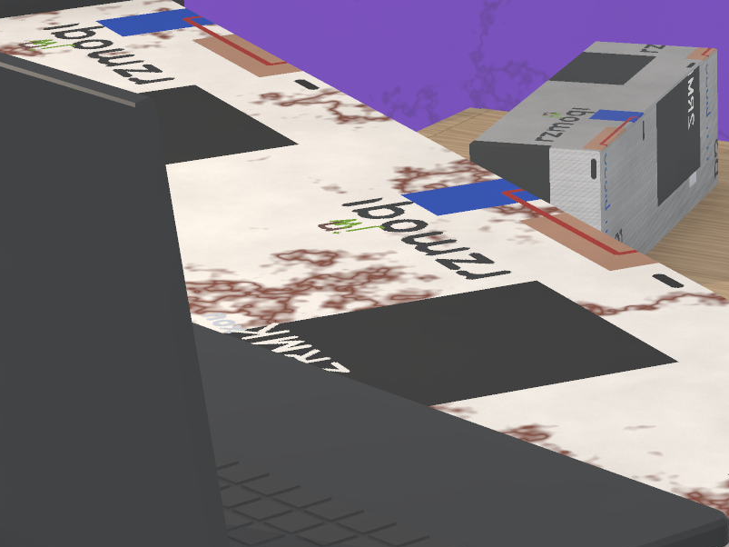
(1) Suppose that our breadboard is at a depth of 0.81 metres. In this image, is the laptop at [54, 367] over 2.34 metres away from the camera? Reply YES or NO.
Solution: NO
